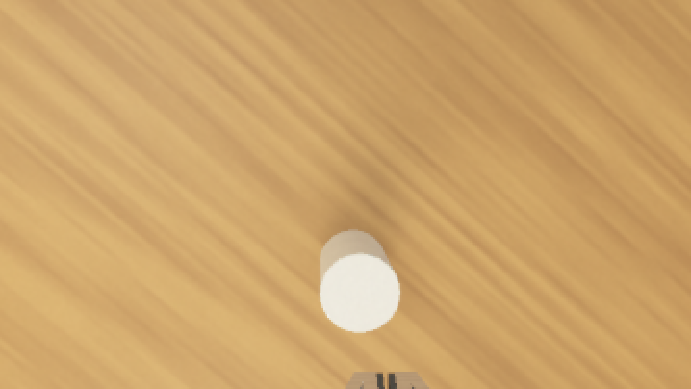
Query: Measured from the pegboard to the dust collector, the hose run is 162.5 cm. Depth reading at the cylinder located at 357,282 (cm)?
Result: 21.5 cm.
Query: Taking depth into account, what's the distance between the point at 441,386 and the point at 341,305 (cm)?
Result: 6.9 cm.
